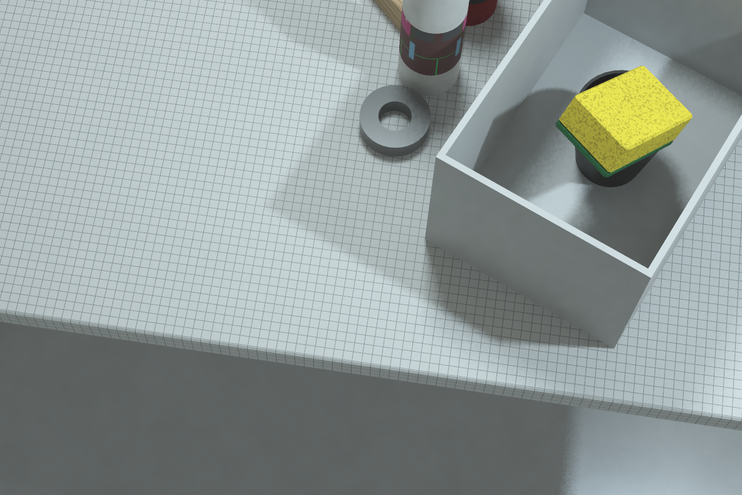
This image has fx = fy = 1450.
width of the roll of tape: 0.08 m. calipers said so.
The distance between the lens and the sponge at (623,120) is 1.47 m.
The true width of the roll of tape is 0.08 m.
